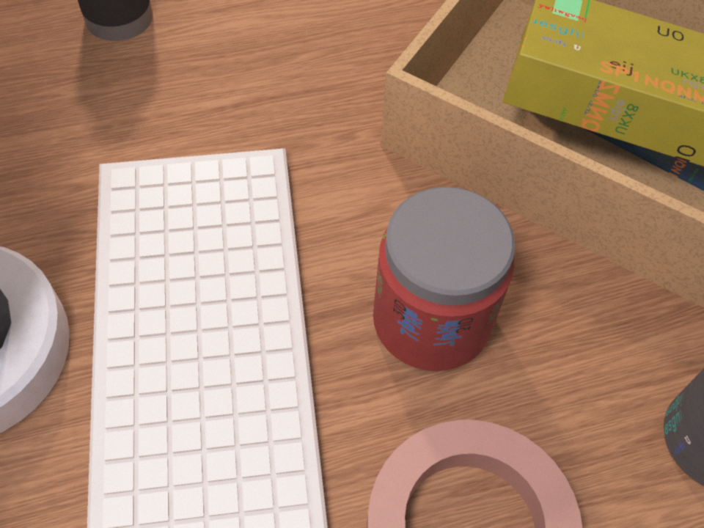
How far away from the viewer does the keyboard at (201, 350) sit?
approximately 50.6 centimeters
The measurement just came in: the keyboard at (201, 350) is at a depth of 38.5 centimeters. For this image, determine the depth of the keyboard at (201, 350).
38.5 centimeters
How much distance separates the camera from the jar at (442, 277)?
approximately 33.3 centimeters
